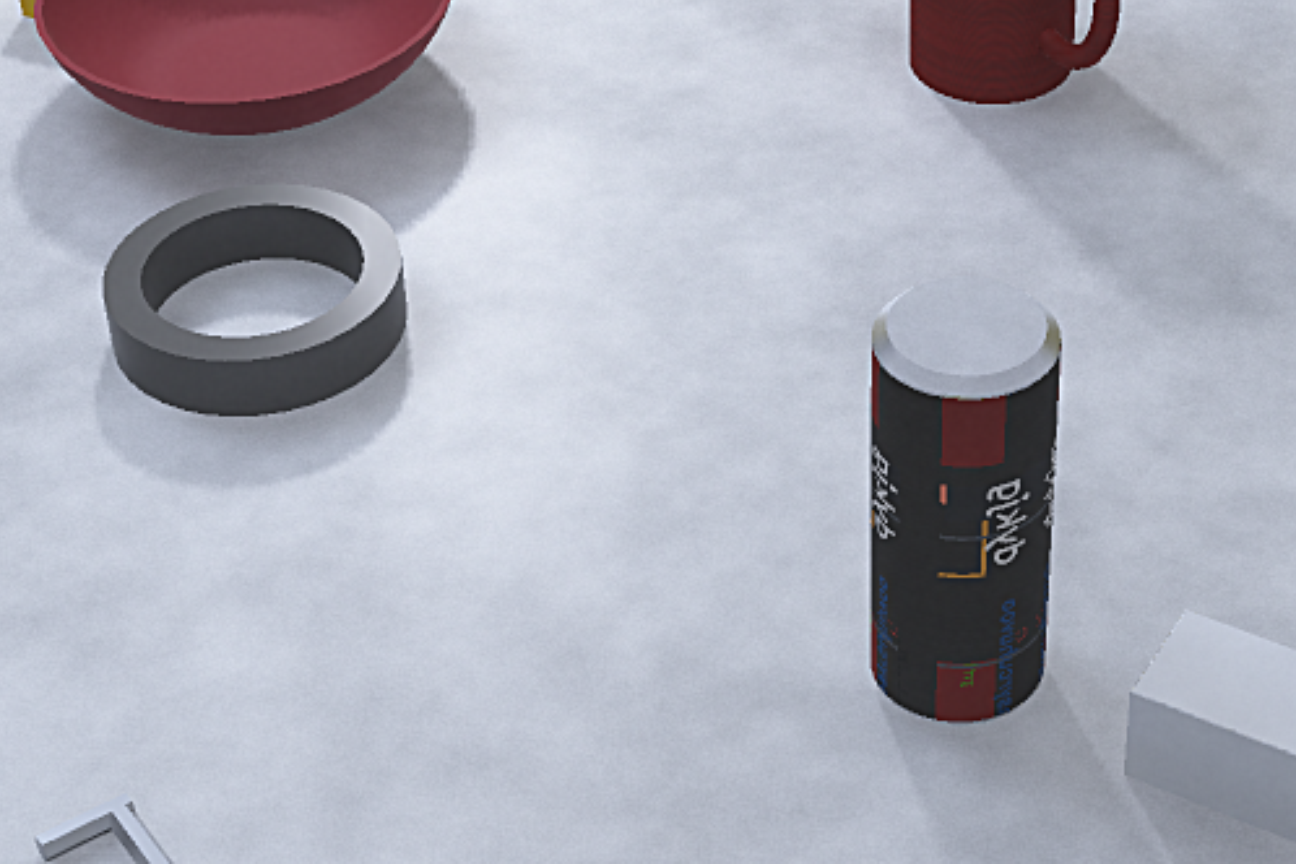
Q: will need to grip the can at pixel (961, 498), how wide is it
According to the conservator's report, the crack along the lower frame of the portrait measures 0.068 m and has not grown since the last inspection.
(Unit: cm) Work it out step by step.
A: Distance: about 85.4 cm
Edge pixels: (873, 498), (1053, 500)
Apparent span = sqrt((1053 - 873)^2 + (500 - 498)^2) = 180 px
Focal length: about 3000 px
True span = distance * apparent span / focal length = 85.4 * 180 / 3000 = 5.1 cm
